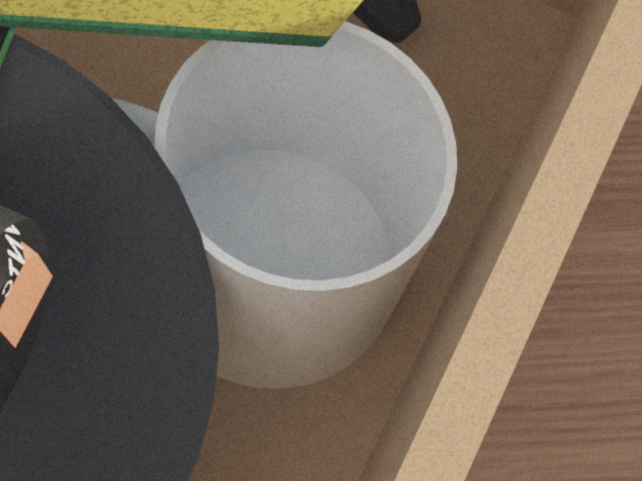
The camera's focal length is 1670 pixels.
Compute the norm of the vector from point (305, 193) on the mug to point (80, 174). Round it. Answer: 5 inches
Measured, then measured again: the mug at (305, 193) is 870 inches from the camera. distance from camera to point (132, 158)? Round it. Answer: 18 inches
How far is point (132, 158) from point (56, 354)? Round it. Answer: 2 inches
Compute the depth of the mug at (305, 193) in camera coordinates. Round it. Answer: That 870 inches doesn't fit this picture. I'd estimate 22 inches.
